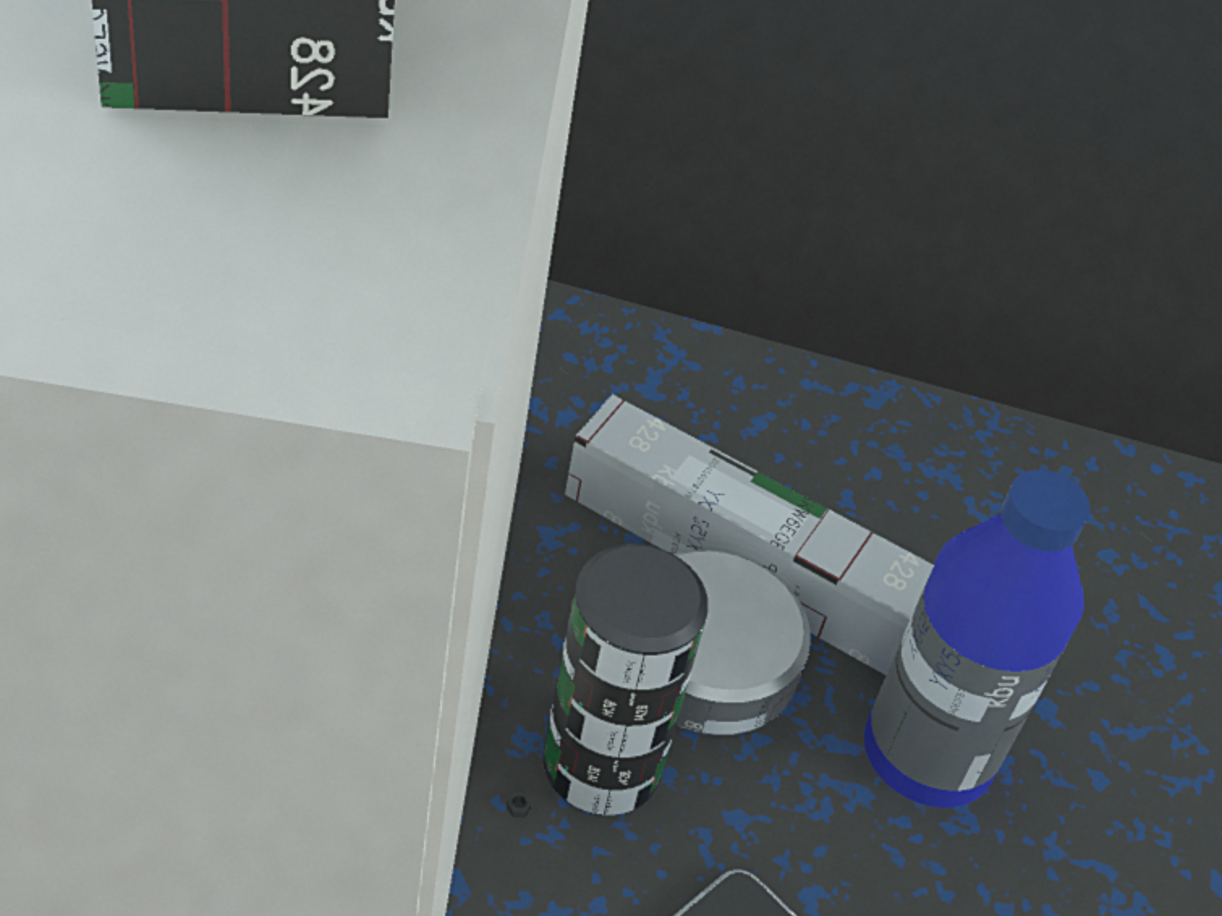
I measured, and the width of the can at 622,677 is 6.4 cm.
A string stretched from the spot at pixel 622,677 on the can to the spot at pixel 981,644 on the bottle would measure 18.4 cm.
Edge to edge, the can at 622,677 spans 6.4 cm.
